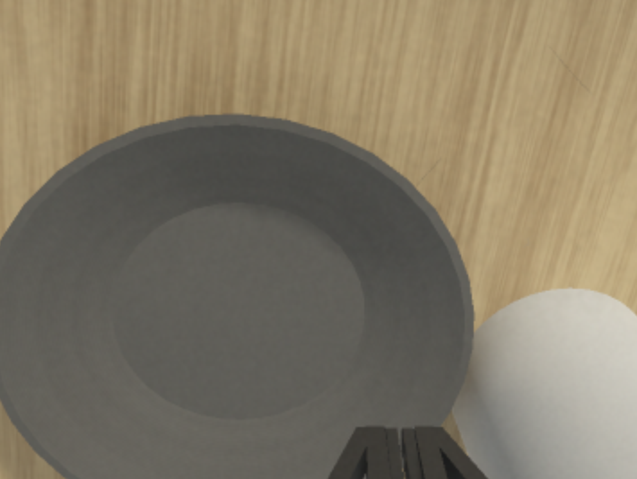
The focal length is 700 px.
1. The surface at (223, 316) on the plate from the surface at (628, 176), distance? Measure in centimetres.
14.1
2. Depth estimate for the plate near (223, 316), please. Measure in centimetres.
23.2
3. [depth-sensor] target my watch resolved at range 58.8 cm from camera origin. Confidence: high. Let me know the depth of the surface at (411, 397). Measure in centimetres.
23.5
